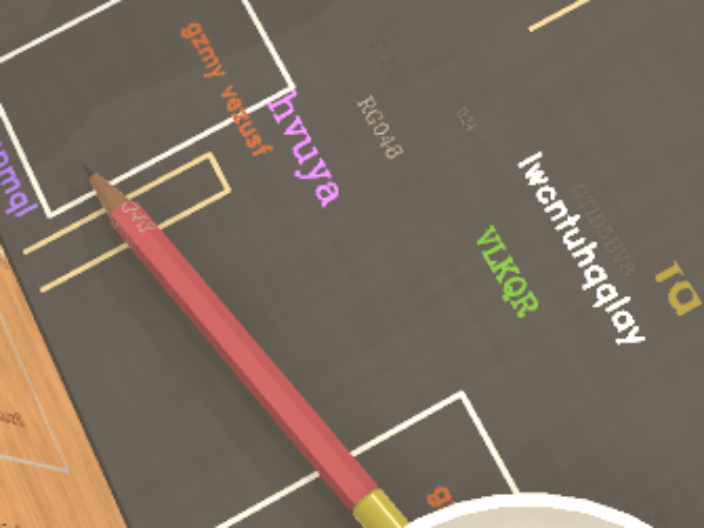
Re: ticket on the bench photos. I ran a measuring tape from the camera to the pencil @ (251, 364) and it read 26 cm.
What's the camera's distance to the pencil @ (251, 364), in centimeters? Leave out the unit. 26
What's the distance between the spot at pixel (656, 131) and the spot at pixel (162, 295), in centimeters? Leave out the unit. 13.8
